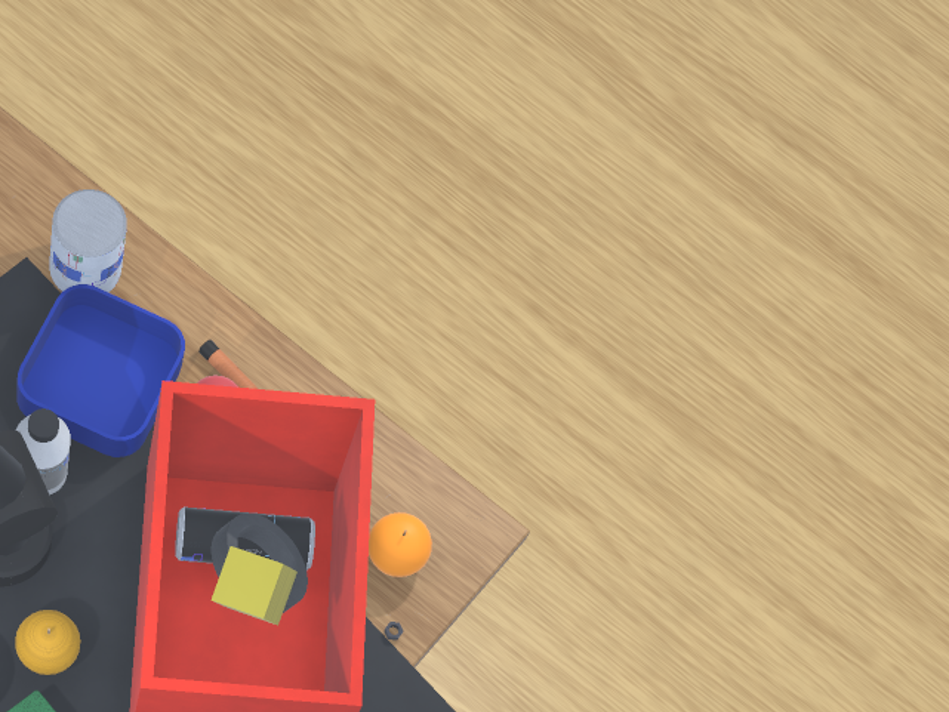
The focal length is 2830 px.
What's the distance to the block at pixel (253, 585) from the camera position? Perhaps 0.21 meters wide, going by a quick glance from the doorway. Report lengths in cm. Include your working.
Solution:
Actual size ≈ 6.6 cm
Edge pixels: (220, 573), (287, 597)
Size in the image = √((287 − 220)² + (597 − 573)²) = 71 px
Distance = focal length × actual size / size in the image = 2830 × 6.6 / 71 = 263.1 cm
